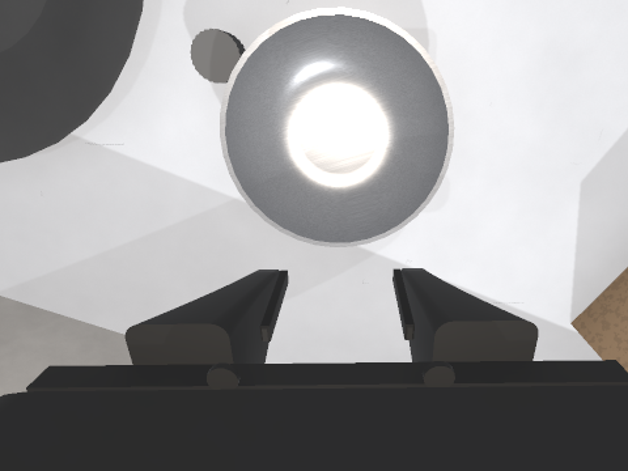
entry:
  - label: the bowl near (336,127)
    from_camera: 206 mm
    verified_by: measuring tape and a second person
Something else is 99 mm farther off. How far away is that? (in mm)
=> 305
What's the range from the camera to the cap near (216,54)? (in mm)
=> 188
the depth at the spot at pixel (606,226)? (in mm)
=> 218
